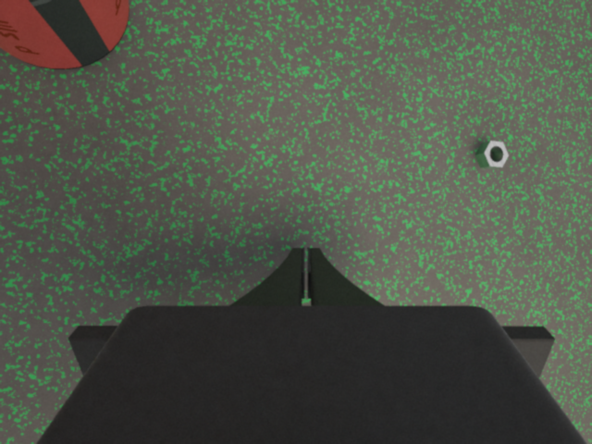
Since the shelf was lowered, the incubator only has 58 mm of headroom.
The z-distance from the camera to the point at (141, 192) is 141 mm.
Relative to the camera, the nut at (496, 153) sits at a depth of 179 mm.
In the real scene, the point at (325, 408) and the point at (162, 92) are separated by 134 mm, point to point.
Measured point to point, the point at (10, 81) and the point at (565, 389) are 303 mm apart.
